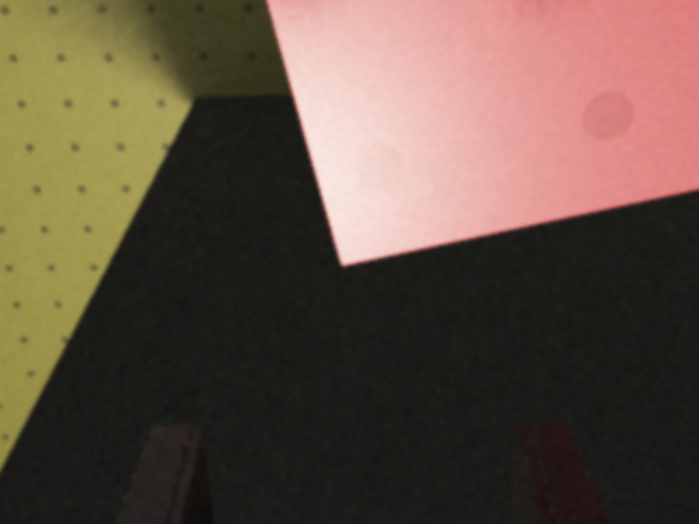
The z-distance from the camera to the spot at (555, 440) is 4.4 inches.
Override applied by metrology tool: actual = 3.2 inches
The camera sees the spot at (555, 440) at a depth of 3.2 inches.
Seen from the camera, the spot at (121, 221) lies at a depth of 33 inches.
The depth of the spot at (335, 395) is 15.5 inches.
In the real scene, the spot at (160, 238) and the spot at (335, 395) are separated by 7.5 inches, point to point.
